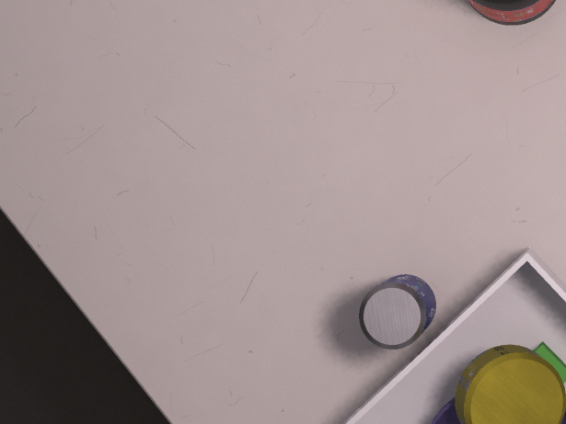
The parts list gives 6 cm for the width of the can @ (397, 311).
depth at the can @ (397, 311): 185 cm
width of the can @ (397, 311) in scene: 6 cm
